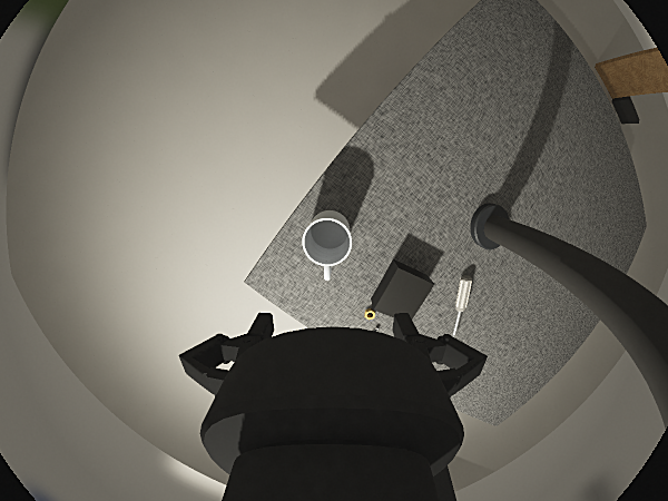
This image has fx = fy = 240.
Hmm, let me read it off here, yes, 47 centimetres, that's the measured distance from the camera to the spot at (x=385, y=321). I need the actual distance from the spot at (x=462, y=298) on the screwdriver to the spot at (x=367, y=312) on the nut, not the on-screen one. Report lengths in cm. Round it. 19 centimetres.
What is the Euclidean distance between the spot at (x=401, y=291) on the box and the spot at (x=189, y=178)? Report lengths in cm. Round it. 108 centimetres.
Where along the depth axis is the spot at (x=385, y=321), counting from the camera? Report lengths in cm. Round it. 47 centimetres.
